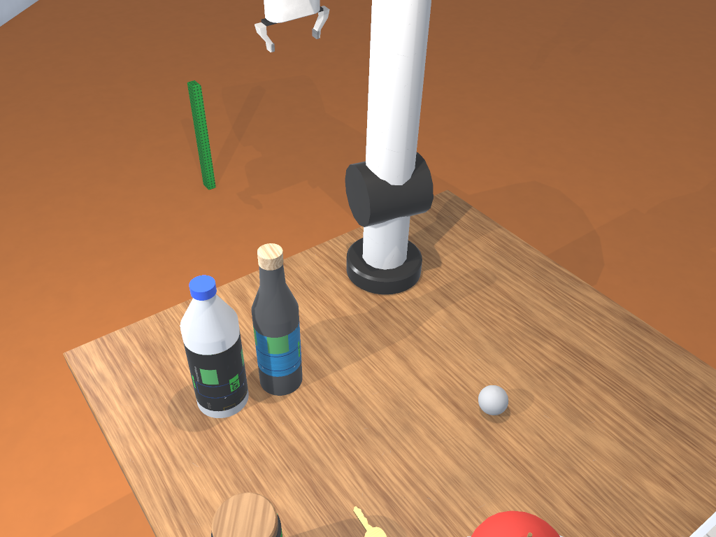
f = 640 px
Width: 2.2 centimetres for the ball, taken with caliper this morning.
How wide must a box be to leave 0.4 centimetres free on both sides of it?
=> It works out to 3 centimetres.
